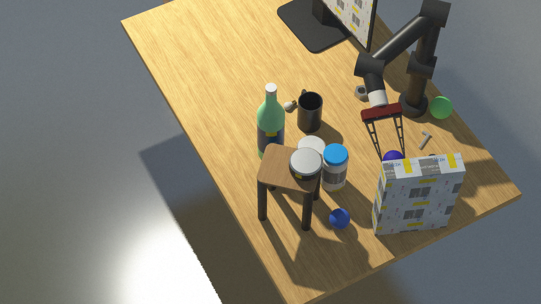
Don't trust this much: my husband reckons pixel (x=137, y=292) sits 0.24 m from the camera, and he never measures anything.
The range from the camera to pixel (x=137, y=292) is 2.97 m.
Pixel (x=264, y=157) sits 2.27 m from the camera.
